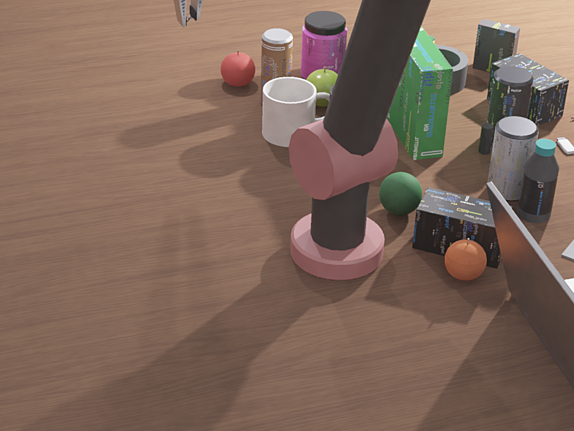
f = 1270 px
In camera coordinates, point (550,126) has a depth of 7.2 feet.
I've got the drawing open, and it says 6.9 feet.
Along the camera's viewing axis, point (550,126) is 6.9 feet out.
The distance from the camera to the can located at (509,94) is 6.5 feet.
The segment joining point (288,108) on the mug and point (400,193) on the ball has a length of 0.9 feet.
